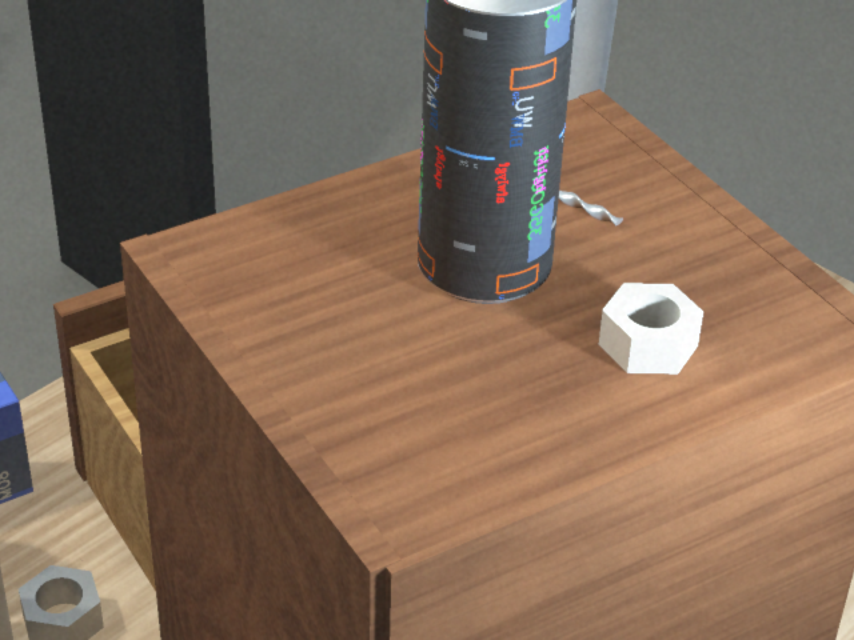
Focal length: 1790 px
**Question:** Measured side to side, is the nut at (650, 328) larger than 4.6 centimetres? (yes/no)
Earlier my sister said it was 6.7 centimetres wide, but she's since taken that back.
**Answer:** no

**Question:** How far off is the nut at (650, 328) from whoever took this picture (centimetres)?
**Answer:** 65.1 centimetres

